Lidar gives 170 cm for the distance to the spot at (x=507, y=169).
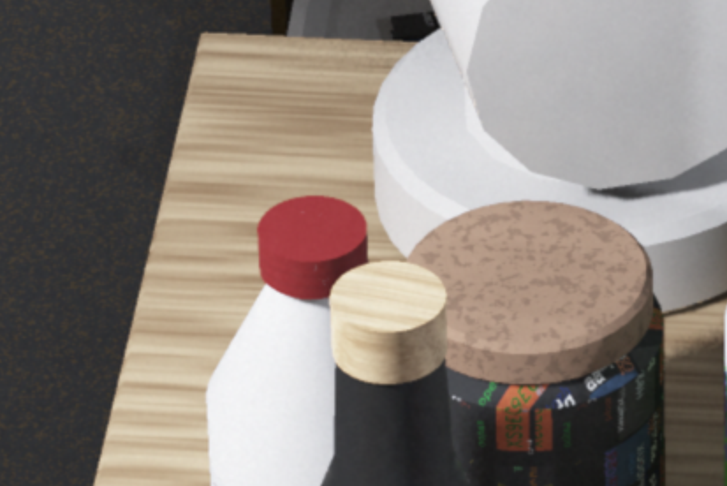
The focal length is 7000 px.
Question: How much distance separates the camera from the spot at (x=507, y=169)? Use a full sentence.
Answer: The distance from the camera to the spot at (x=507, y=169) is 170 cm.

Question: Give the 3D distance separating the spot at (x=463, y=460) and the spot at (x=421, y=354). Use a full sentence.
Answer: The distance from the spot at (x=463, y=460) to the spot at (x=421, y=354) is 18 cm.

